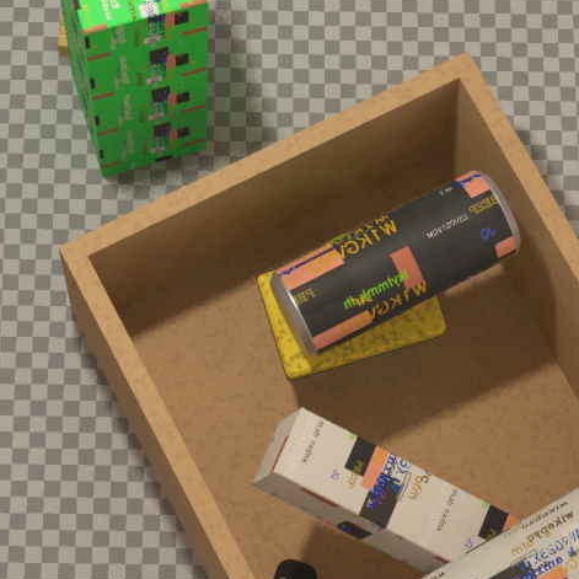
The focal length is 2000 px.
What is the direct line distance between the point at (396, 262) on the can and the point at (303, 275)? 5.1cm
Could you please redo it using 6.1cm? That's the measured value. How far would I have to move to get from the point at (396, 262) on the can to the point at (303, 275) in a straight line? 6.1cm
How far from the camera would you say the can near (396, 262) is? 130.2cm
